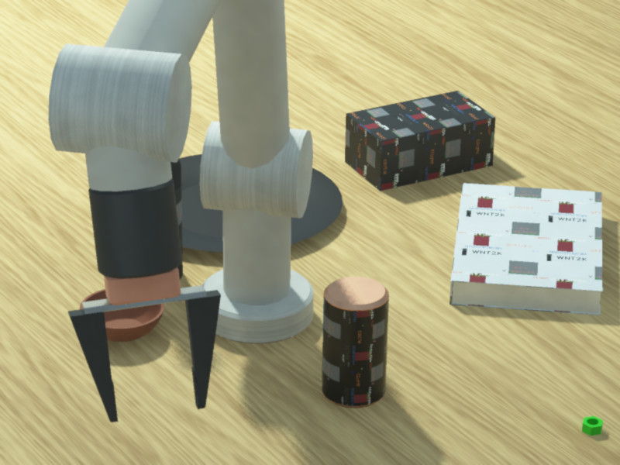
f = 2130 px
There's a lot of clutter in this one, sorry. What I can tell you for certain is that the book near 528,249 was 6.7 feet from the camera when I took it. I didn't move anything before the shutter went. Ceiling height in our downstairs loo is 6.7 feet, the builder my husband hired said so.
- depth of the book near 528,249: 6.7 feet
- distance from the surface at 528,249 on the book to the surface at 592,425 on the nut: 0.9 feet
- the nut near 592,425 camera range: 5.9 feet
